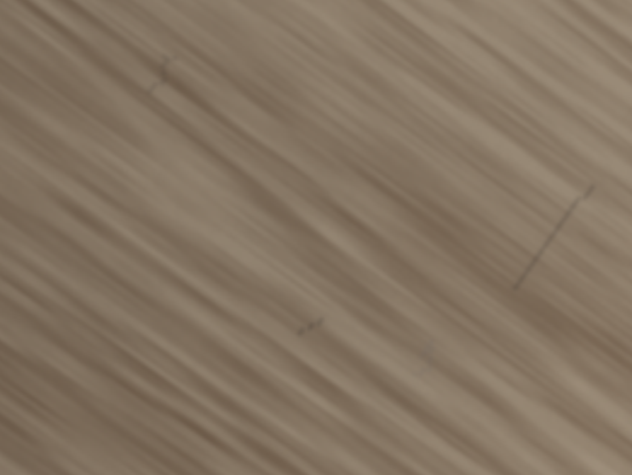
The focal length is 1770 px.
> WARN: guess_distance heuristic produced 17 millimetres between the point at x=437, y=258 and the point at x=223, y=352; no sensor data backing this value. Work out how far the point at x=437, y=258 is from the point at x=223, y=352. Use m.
0.023 meters
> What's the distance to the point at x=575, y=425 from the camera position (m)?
0.18 meters
